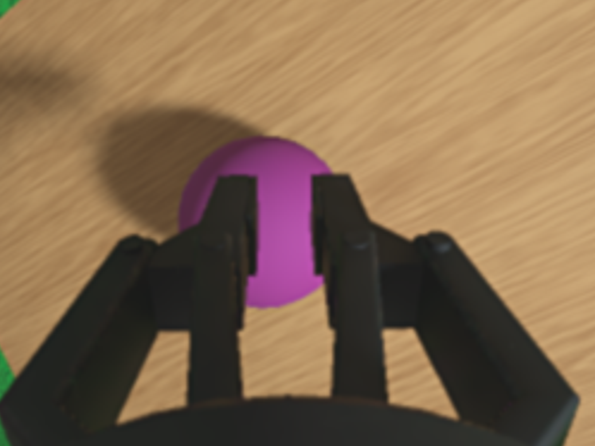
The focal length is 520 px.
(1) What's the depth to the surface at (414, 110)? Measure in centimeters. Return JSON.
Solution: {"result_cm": 23}
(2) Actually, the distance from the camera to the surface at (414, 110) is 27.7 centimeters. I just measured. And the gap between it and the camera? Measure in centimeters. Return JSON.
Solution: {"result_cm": 27.7}
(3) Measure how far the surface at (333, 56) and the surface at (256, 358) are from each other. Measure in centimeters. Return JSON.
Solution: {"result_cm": 19.1}
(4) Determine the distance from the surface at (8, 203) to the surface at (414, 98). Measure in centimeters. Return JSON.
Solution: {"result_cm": 29}
